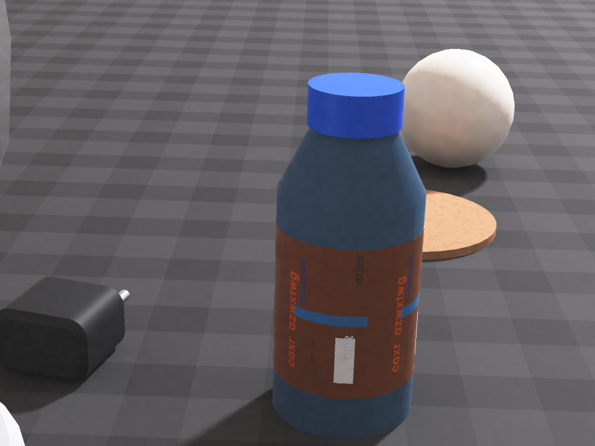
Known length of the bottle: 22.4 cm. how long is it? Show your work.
Actual size: about 22.4 cm, as given
No estimate is needed, so the answer is 22.4 cm.
